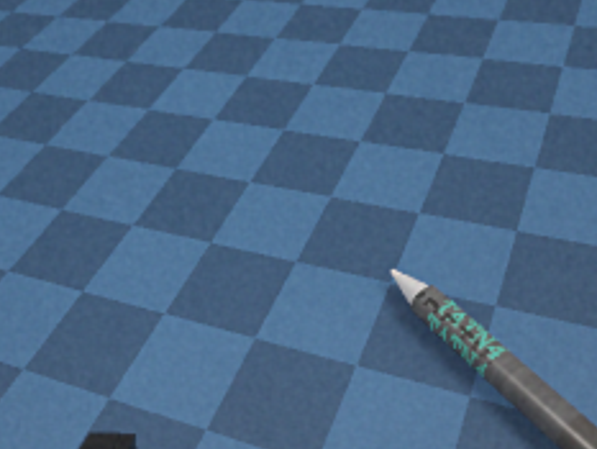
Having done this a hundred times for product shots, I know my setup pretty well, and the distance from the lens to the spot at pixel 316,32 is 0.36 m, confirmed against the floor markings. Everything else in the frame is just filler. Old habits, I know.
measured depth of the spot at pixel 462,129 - 0.29 m
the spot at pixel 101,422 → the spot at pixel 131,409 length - 0.01 m
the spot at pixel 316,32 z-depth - 0.36 m
